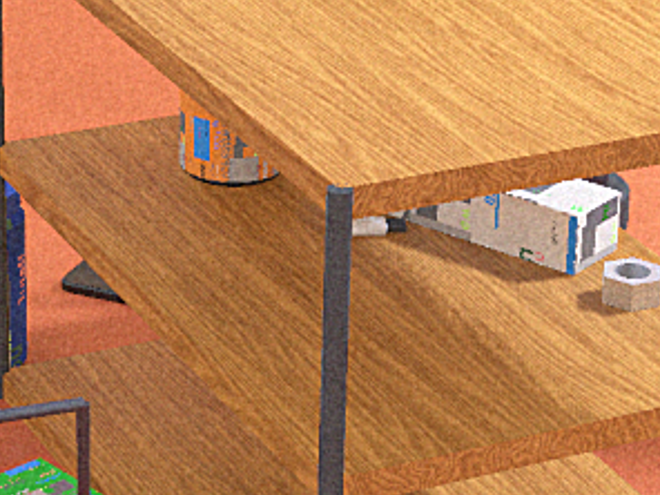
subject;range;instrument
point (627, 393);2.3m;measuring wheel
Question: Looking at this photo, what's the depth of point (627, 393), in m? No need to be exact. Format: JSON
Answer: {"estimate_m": 2.3}

